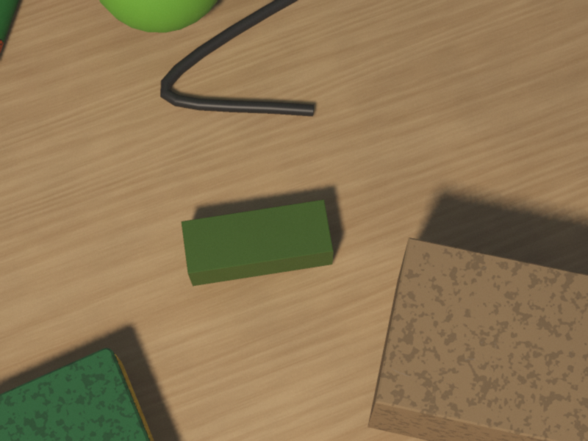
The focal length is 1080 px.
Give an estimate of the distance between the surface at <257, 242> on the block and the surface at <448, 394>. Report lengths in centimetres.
11.8
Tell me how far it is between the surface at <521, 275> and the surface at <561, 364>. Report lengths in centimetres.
3.9
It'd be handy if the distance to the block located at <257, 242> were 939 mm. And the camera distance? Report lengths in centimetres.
48.9
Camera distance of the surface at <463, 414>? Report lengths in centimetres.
41.8
